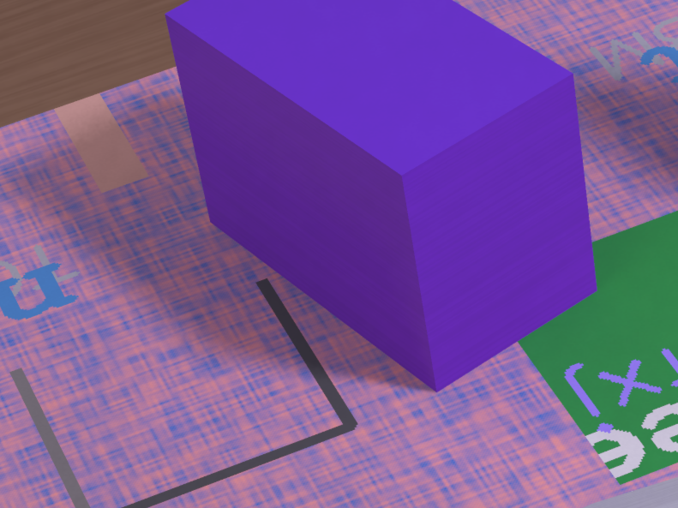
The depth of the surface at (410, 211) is 72.5 cm.
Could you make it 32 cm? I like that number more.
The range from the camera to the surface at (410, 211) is 72.5 cm.
